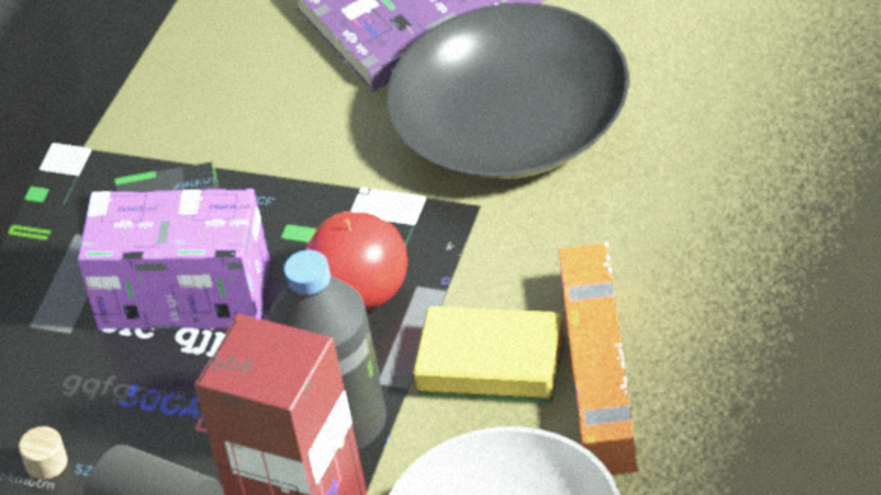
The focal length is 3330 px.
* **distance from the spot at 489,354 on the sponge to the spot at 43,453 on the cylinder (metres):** 0.34
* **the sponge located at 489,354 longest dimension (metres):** 0.11
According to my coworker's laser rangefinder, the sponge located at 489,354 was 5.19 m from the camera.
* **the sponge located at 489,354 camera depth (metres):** 5.19
